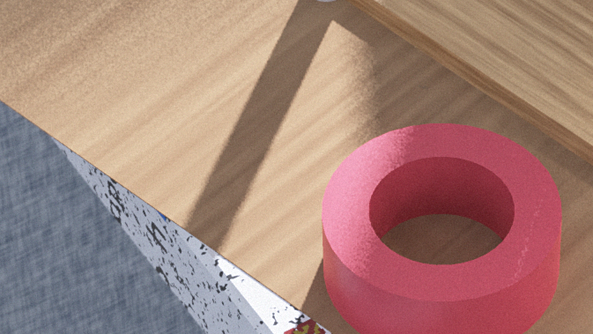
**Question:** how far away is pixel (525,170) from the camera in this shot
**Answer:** It's about 66.7 centimetres away.

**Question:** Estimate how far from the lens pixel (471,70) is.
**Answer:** 70.9 centimetres or so.

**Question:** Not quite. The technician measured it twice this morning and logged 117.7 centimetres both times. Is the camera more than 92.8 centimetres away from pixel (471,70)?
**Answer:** Yes

